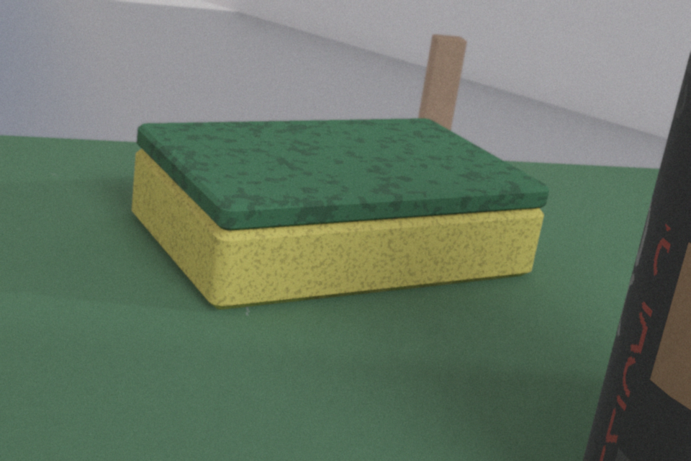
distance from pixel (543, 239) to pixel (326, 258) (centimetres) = 9
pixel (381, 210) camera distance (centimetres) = 25
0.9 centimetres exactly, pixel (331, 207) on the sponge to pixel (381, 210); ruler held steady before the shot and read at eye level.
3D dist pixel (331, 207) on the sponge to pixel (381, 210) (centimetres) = 0.9
